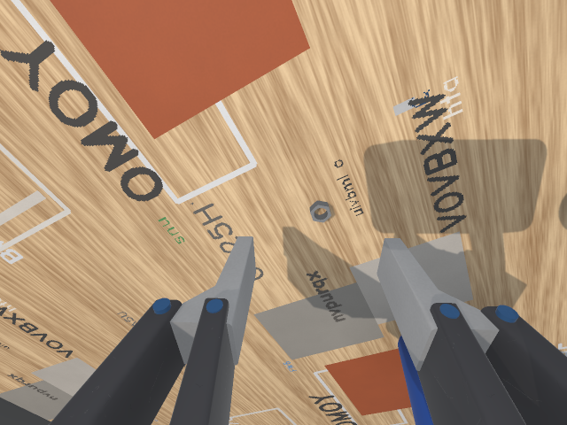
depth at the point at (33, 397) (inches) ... 10.1
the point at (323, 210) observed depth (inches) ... 5.3
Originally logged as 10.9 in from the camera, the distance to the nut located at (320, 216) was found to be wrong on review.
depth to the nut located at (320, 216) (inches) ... 5.3
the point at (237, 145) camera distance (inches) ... 4.7
